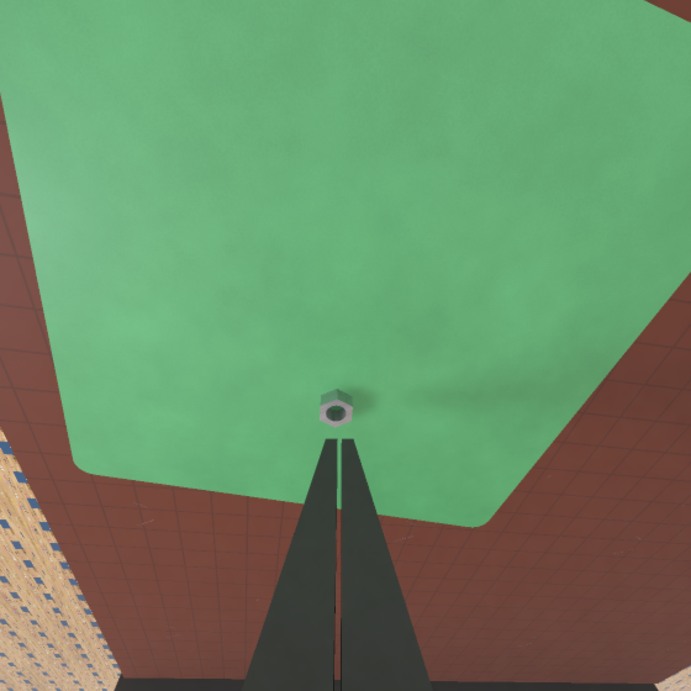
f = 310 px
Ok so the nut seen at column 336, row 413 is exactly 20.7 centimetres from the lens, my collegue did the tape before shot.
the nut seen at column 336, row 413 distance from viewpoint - 20.7 centimetres
